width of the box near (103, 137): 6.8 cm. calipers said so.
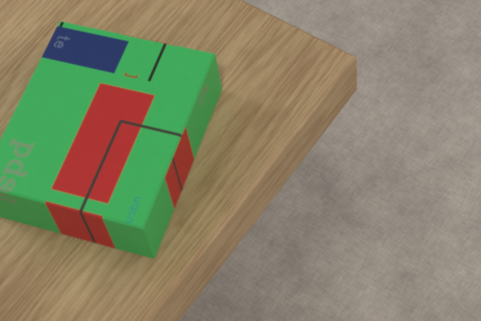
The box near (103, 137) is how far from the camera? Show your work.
True size = 6.8 cm, as given
Opposite edges: (19, 100), (190, 168)
Size in pixels = √((190 - 19)² + (168 - 100)²) = 184 px
Focal length ≈ 1070 px
Distance from the camera = focal length · true size / size in pixels = 1070 · 6.8 / 184 = 39.5 cm
